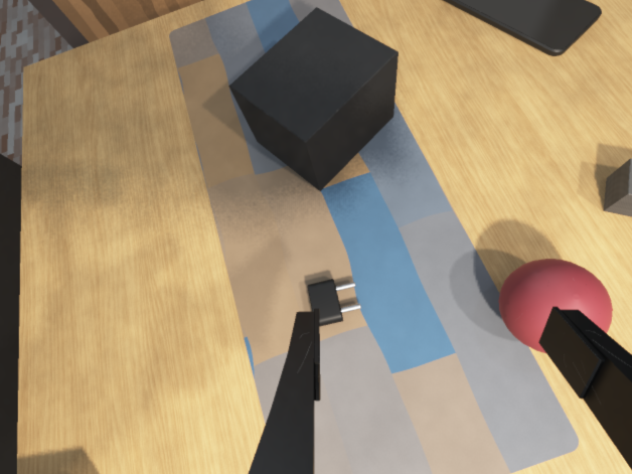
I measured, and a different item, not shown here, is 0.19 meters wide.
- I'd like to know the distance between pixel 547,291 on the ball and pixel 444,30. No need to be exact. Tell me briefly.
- Somewhere around 0.31 meters.
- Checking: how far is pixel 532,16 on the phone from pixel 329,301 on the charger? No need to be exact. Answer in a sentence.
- I get 0.36 meters.
